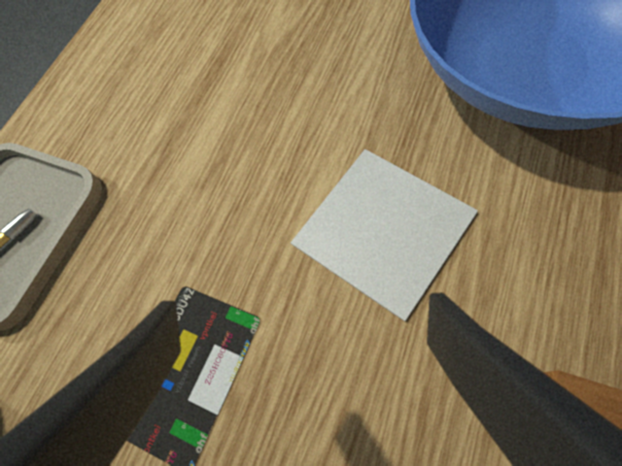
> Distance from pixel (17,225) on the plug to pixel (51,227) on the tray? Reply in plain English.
Between pixel (51,227) on the tray and pixel (17,225) on the plug, the distance is 20 mm.
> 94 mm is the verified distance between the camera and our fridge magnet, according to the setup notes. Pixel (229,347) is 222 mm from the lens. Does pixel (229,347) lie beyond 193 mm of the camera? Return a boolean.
True
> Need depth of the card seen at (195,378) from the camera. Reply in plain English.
Measured from the camera, the card seen at (195,378) is 218 mm away.
